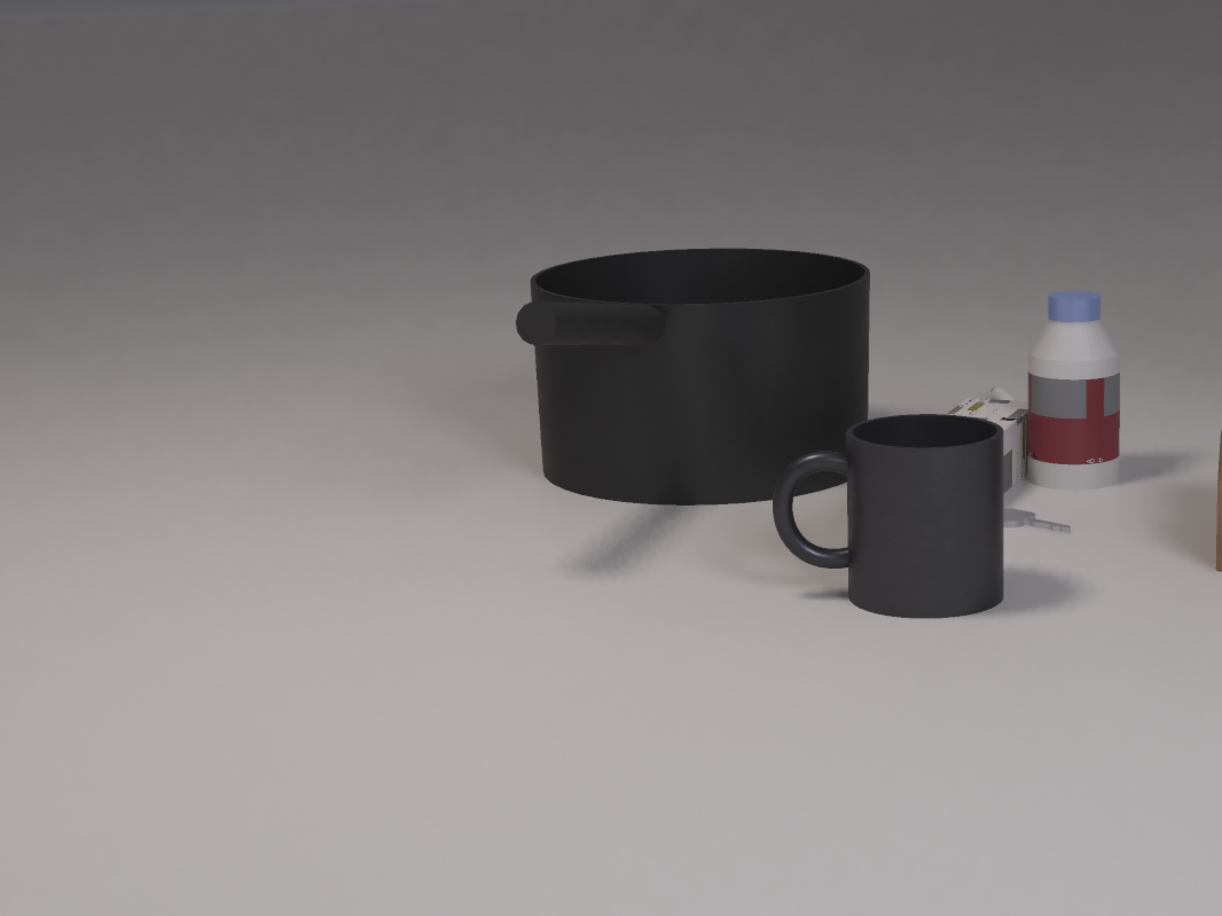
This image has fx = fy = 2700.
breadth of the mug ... 0.11 meters
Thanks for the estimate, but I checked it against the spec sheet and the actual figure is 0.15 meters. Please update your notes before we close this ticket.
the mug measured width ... 0.15 meters
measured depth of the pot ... 2.01 meters
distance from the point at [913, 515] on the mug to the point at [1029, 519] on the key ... 0.25 meters
